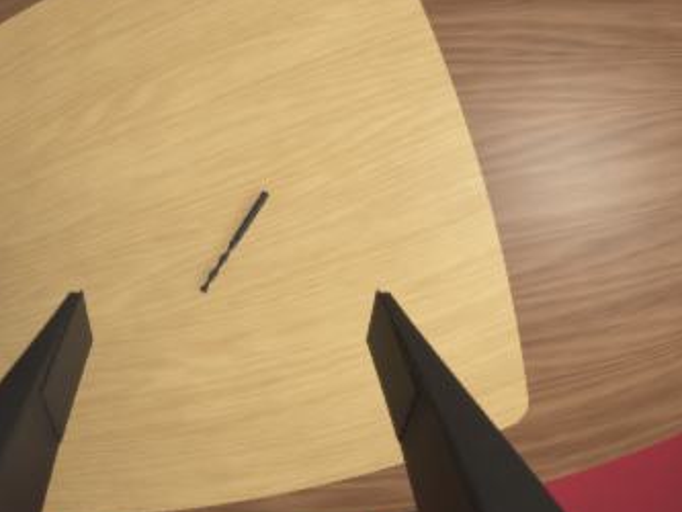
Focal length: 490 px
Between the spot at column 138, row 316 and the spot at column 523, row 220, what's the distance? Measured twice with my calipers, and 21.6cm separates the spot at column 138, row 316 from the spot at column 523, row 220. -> It comes to 21.6cm.
